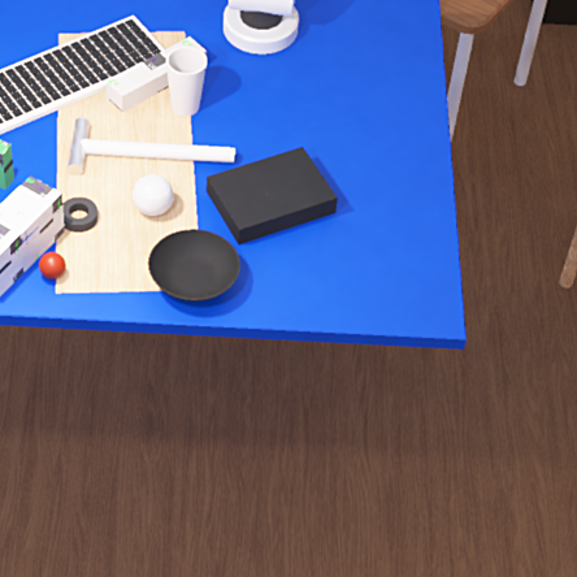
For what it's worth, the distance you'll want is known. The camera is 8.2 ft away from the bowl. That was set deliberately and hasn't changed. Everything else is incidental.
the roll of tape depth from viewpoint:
8.4 ft
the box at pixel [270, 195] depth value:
8.4 ft
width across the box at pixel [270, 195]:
0.6 ft
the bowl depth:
8.2 ft
